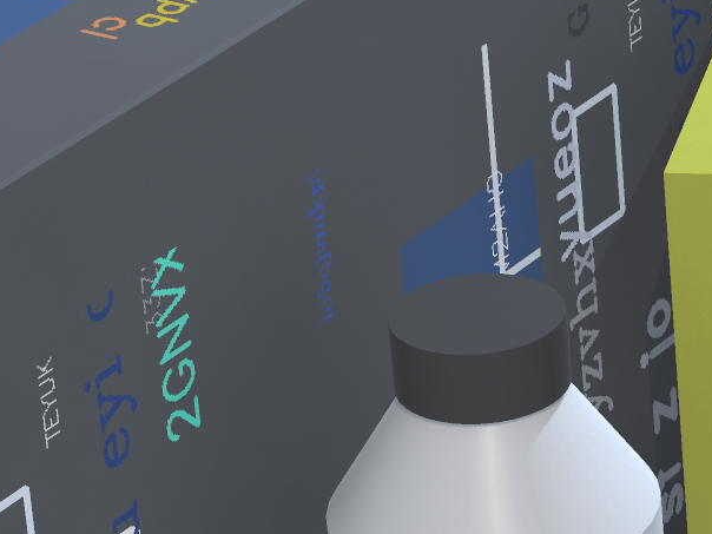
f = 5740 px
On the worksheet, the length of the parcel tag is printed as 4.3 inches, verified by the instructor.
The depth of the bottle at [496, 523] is 37.5 inches.
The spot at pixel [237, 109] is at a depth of 38.2 inches.
